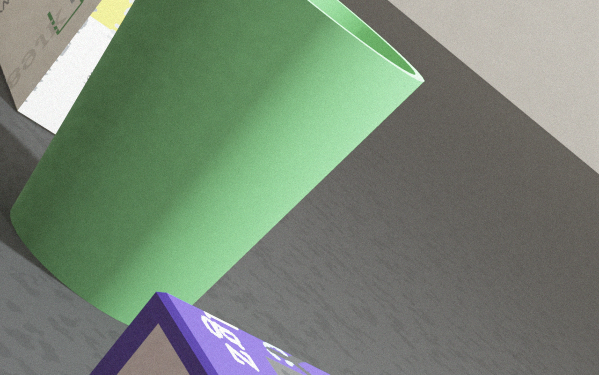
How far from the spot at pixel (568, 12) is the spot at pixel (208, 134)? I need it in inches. 109.3 inches
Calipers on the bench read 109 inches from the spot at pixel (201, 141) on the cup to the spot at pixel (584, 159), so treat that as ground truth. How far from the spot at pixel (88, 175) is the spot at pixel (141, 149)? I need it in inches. 0.7 inches
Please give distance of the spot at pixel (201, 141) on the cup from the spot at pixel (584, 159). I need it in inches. 109 inches
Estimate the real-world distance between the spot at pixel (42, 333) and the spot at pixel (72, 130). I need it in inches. 2.6 inches
